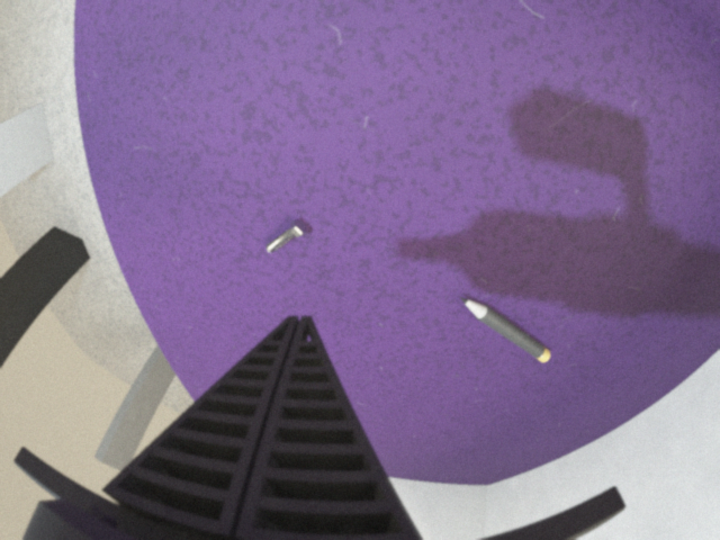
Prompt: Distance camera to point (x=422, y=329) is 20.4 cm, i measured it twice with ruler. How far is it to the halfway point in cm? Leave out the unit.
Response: 10.2

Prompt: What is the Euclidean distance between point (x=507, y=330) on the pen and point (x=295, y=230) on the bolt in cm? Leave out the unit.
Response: 14.8

